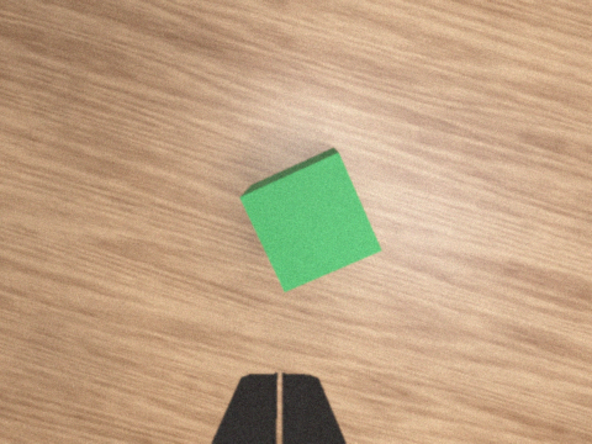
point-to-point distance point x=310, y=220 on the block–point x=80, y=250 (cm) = 10.9
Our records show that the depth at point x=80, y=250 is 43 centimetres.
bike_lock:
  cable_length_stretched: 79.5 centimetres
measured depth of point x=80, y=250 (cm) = 43
